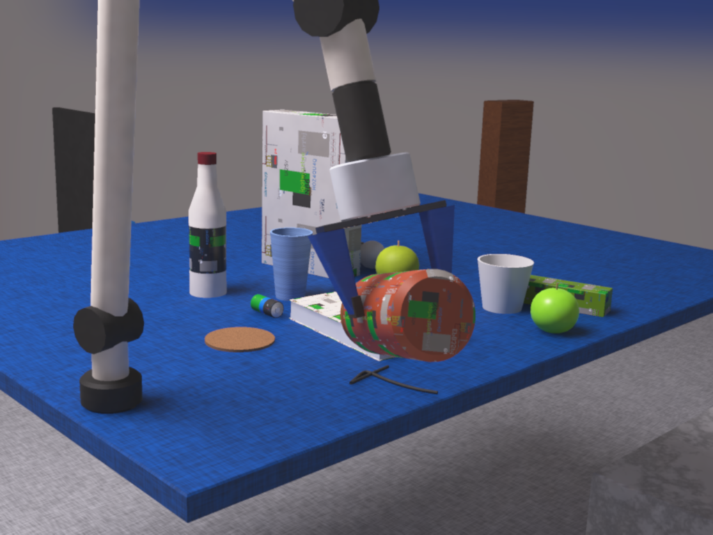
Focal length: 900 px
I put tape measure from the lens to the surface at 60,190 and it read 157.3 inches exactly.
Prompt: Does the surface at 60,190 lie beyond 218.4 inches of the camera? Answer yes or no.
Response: no

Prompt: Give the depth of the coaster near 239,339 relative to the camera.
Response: about 41.9 inches

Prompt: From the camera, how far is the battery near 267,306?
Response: about 45.5 inches

